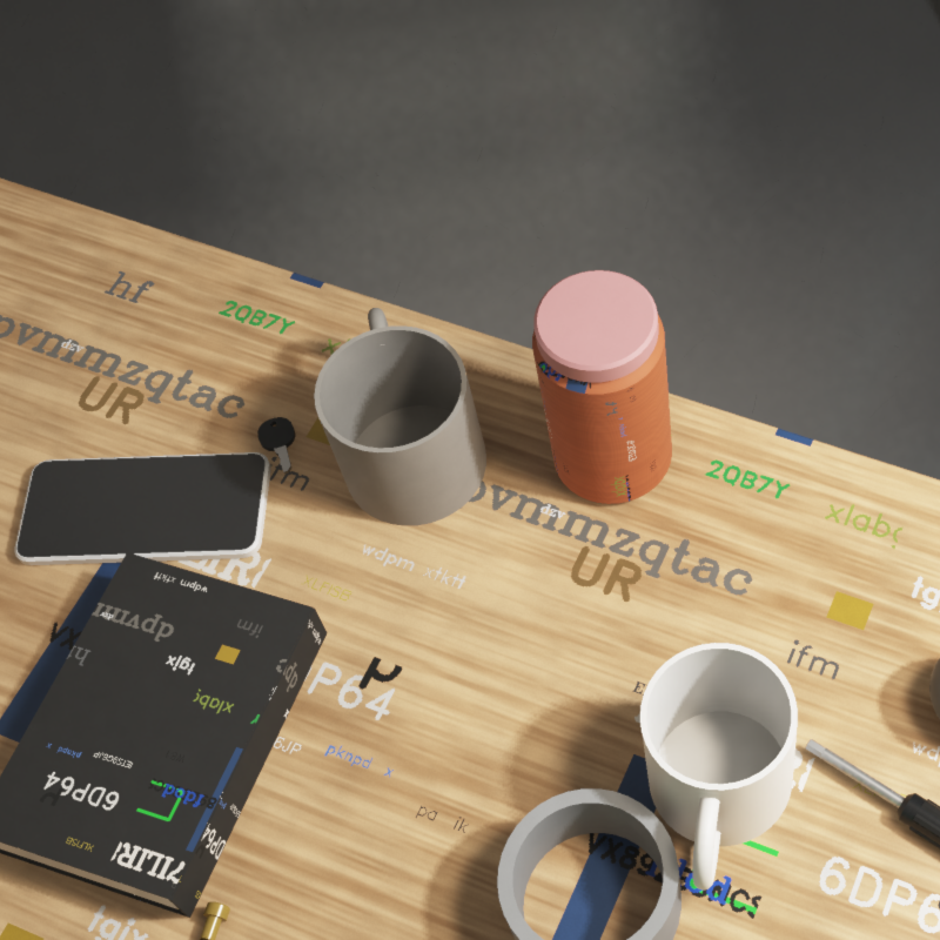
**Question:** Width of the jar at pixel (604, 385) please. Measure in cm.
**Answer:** 7 centimeters.

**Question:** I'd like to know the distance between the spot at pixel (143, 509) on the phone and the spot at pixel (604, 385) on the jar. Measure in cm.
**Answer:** 31.1 centimeters.

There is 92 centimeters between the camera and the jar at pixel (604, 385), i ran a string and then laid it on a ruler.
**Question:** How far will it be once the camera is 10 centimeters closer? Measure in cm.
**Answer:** 82 centimeters.

